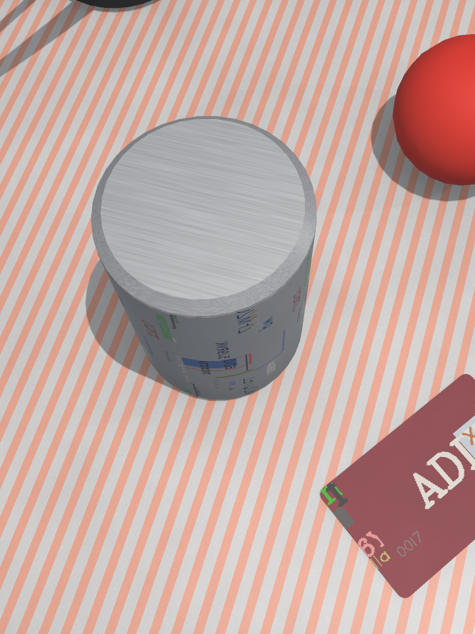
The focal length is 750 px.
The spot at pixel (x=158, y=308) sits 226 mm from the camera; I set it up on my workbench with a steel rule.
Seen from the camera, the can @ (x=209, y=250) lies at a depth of 228 mm.
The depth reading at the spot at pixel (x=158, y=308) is 226 mm.
